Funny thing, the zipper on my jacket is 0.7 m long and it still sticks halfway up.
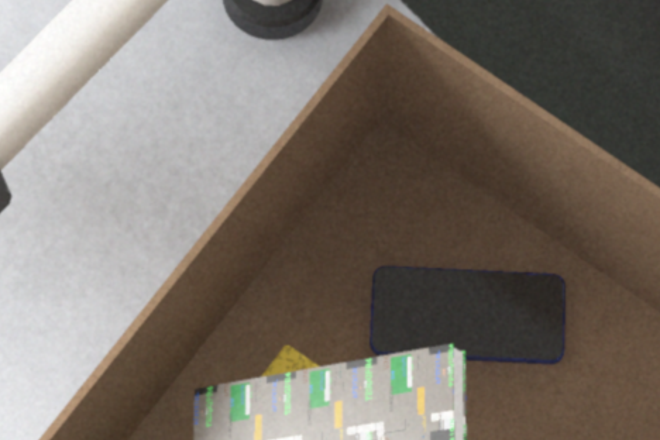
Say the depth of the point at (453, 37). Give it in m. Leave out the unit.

2.9

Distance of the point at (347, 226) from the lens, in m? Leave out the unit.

2.46

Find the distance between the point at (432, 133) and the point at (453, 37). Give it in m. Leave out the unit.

0.47

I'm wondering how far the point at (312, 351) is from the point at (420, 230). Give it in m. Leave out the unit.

0.13

